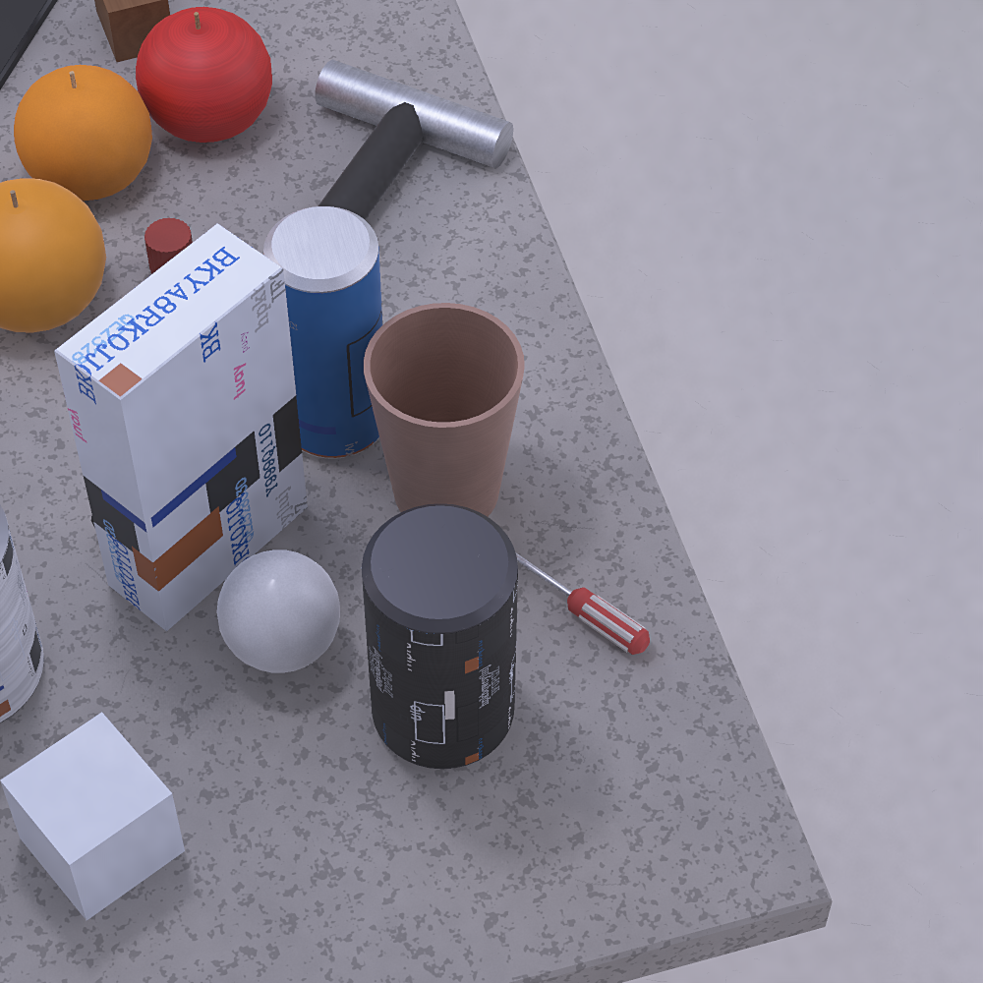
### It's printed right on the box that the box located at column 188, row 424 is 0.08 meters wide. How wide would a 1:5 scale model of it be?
0.016 meters

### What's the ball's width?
0.042 meters

